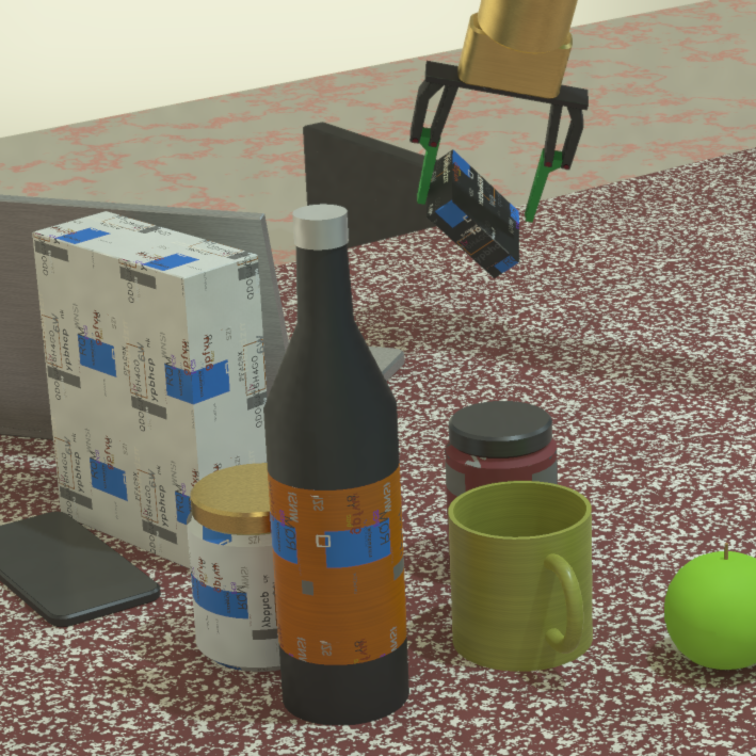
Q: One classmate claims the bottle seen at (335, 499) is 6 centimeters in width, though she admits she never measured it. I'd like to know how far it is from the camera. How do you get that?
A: Actual size ≈ 7.4 cm
Edge pixels: (268, 468), (399, 462)
Size in pixels = √((399 − 268)² + (468 − 462)²) = 131 px
Focal length ≈ 2340 px
Depth = focal length × actual size / size in pixels = 2340 × 7.4 / 131 = 132.2 cm
